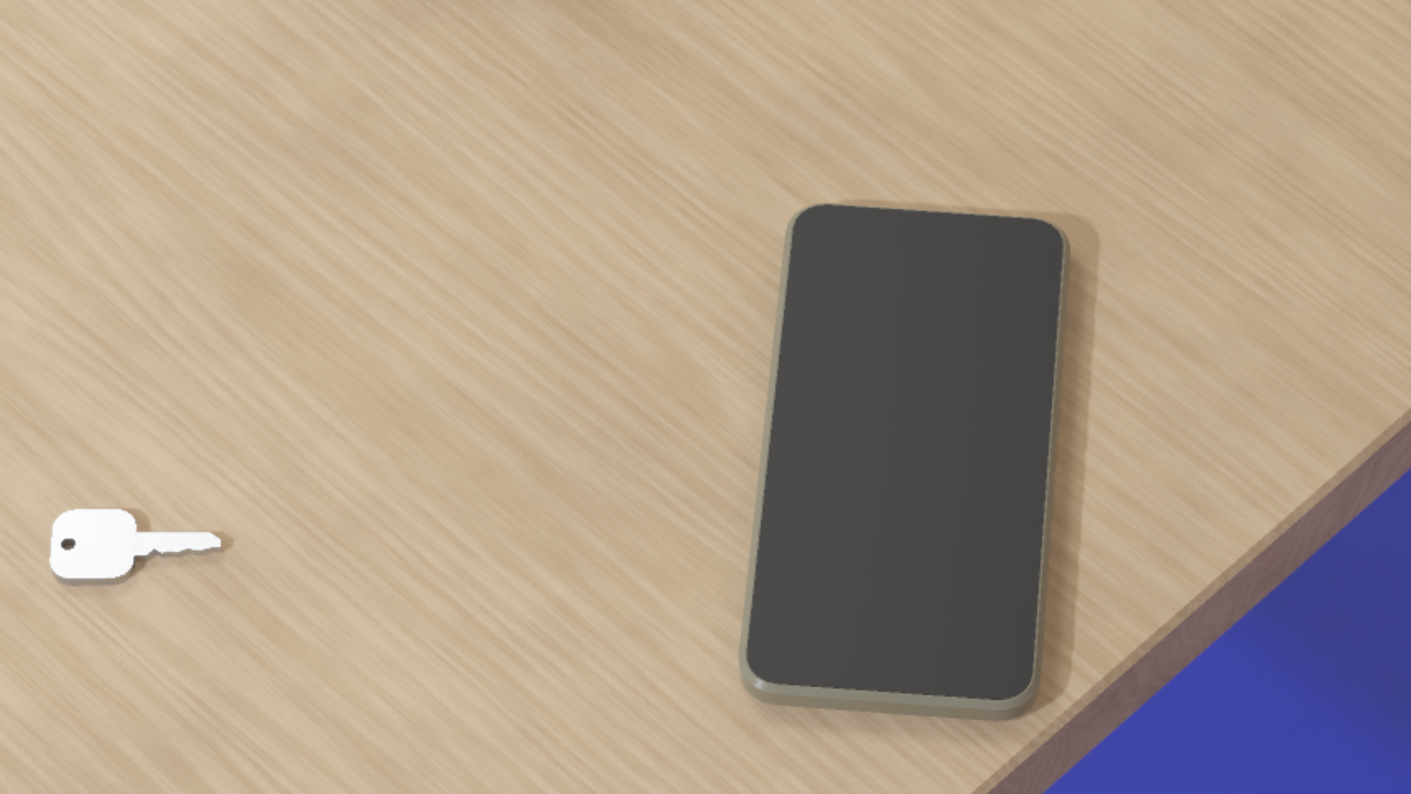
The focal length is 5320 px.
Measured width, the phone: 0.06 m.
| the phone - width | 0.06 m. |
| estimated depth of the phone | 1.09 m. |
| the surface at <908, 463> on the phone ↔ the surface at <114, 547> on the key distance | 0.16 m. |
